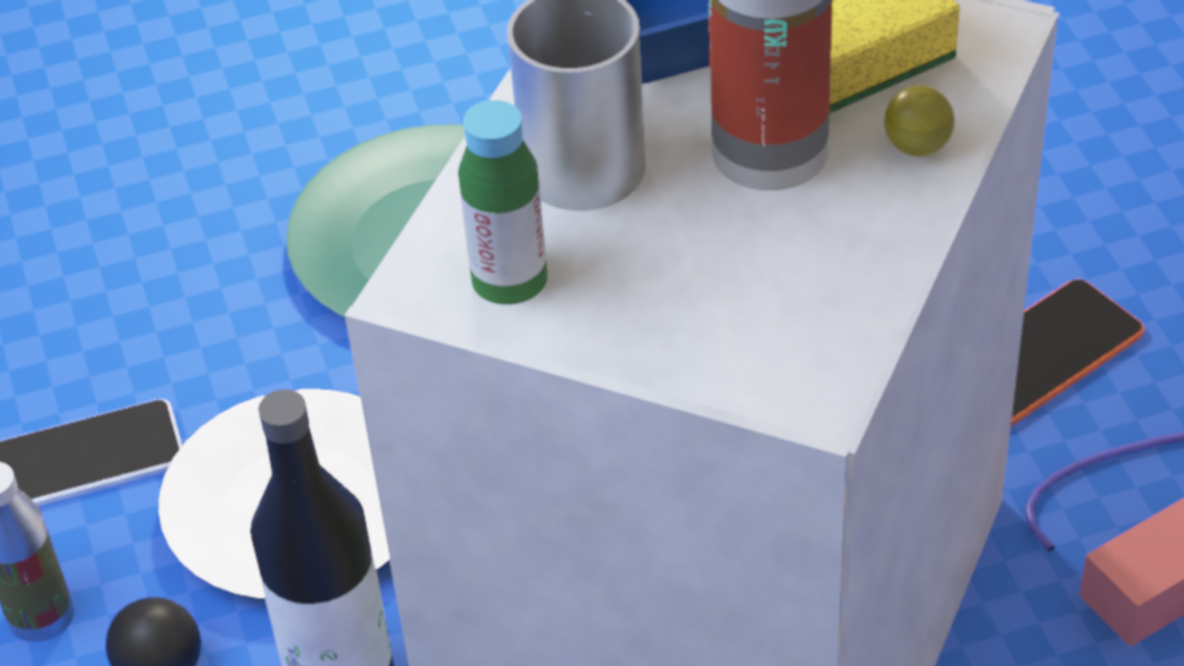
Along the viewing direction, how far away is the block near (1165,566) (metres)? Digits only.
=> 1.73
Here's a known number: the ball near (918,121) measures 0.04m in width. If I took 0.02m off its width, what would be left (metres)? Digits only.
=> 0.02
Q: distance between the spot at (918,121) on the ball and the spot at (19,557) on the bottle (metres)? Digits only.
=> 0.75
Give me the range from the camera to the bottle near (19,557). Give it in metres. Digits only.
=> 1.78
